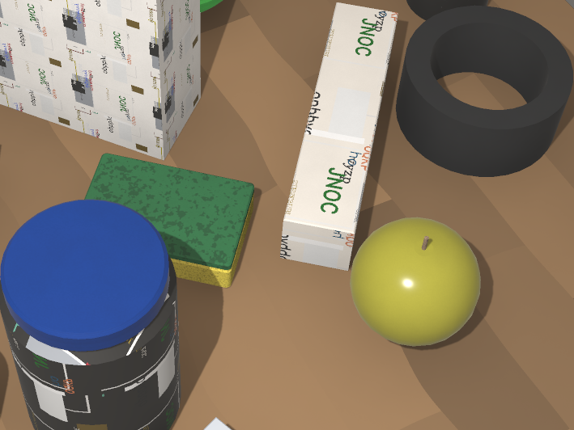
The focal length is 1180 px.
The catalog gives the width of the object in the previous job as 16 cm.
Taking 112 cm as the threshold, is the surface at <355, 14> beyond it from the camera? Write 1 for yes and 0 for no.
0

